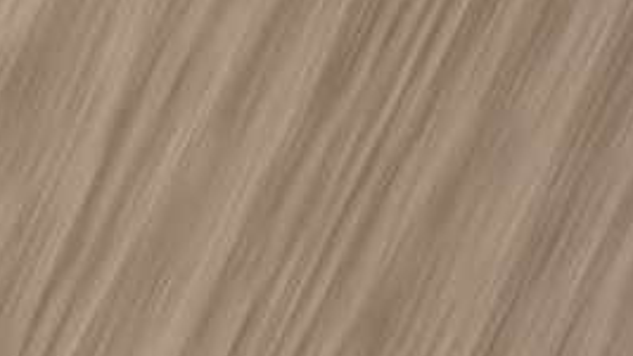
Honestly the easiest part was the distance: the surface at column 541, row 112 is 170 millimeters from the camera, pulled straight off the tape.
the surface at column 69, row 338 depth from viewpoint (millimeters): 166
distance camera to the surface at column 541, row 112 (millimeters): 170
